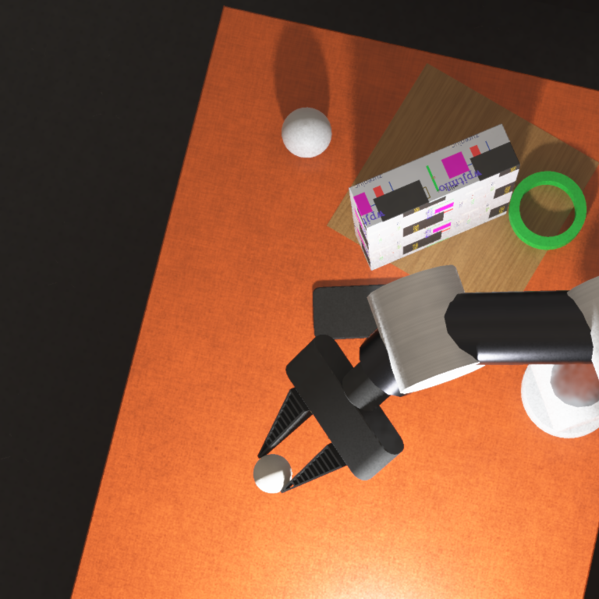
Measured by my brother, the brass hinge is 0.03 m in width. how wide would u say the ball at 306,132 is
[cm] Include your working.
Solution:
Distance ~ 228.3 cm
Edge pixels: (281, 132), (331, 132)
Apparent size = 331 - 281 = 50 px
Focal length ~ 1730 px
Real size = distance * apparent size / focal length = 228.3 * 50 / 1730 = 6.6 cm
